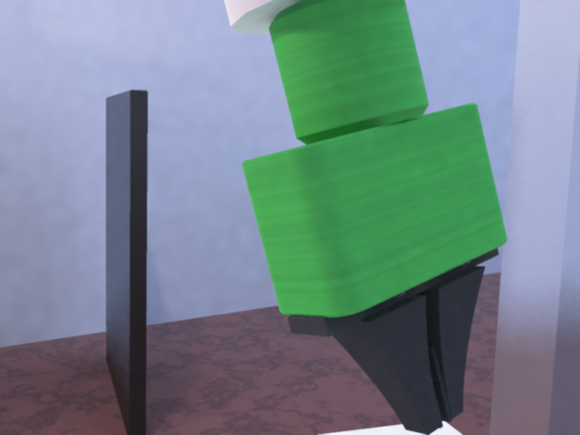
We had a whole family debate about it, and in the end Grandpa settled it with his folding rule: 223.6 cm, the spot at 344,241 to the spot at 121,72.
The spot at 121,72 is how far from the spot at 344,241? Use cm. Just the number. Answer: 223.6
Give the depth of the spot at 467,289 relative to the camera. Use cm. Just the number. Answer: 18.4
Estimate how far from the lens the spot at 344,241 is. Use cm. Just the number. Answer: 15.3
